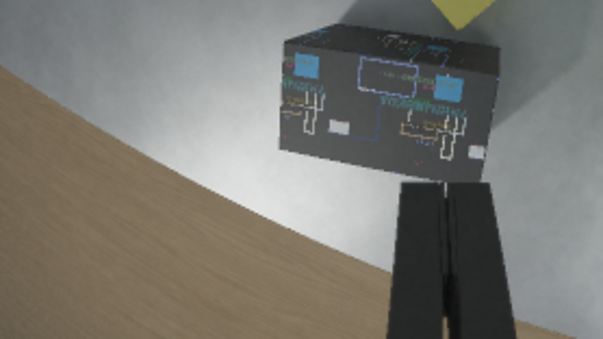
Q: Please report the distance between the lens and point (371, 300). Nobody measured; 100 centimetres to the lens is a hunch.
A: 123.1 centimetres
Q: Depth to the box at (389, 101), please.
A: 21.3 centimetres
